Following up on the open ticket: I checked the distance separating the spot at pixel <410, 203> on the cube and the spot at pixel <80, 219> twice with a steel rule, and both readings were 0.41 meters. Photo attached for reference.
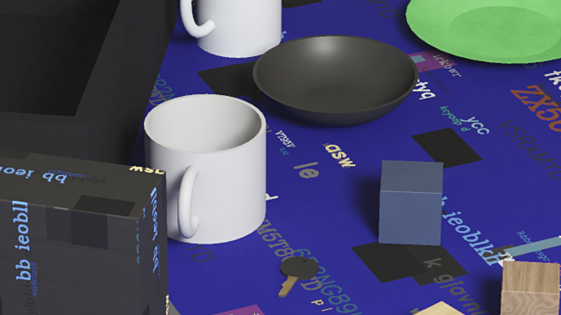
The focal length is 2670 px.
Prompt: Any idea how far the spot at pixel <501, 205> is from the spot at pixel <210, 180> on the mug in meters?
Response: 0.23 meters

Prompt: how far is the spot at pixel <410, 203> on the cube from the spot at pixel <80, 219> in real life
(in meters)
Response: 0.41 meters

